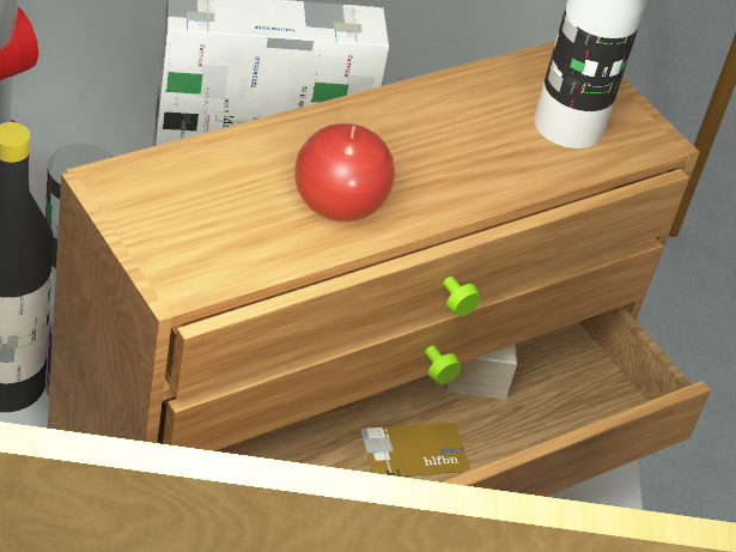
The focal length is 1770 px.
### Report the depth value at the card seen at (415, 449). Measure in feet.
5

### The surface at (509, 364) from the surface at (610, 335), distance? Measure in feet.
0.4

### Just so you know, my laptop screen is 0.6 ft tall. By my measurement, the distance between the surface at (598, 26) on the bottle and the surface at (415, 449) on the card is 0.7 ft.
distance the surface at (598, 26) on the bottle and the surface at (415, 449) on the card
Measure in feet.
0.7

